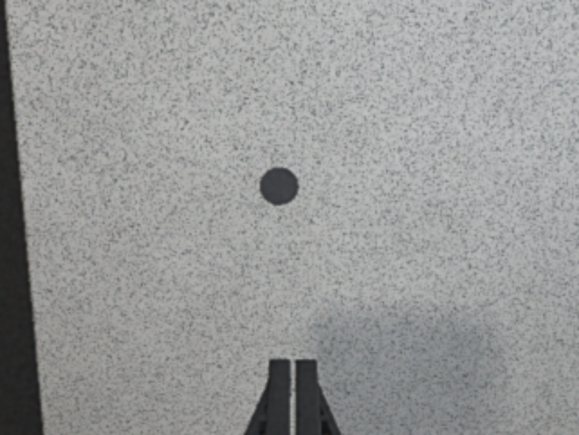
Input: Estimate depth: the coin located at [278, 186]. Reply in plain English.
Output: The camera is separated from the coin located at [278, 186] by 40.9 centimetres.
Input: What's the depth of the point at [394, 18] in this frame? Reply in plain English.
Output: The point at [394, 18] is at a depth of 37.5 centimetres.
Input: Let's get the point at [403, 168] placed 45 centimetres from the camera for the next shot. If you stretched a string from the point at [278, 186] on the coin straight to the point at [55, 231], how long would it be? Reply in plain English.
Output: Measured point to point, the point at [278, 186] on the coin and the point at [55, 231] are 14.7 centimetres apart.
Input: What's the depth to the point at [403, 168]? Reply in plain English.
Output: The distance between the lens and the point at [403, 168] is 41 centimetres.
